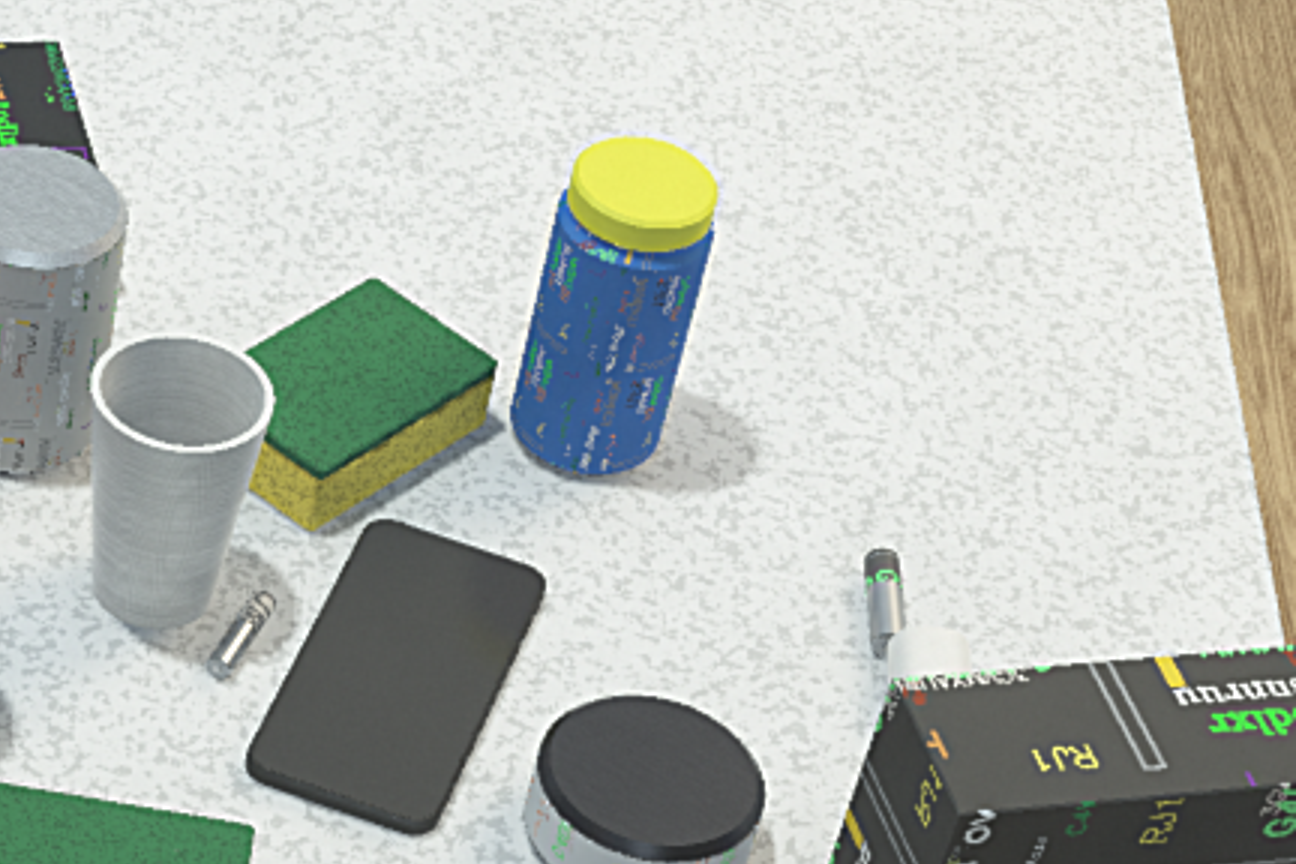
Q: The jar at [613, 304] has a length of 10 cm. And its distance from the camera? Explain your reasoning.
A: True size = 10.0 cm, as given
Endpoints: (573, 472), (656, 140)
Apparent size = sqrt((656 - 573)**2 + (472 - 140)**2) = 342 px
Focal length ~ 4070 px
Distance = focal length * true size / apparent size = 4070 * 10.0 / 342 = 119.0 cm
